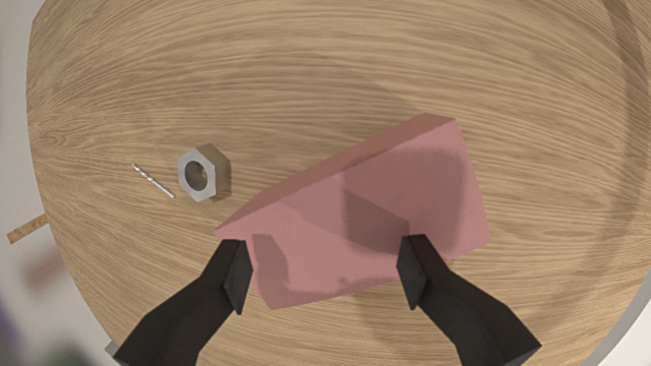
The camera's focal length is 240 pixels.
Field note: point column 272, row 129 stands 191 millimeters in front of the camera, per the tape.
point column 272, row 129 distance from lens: 191 millimeters
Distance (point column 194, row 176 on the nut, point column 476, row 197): 226 millimeters
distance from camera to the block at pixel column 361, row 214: 119 millimeters
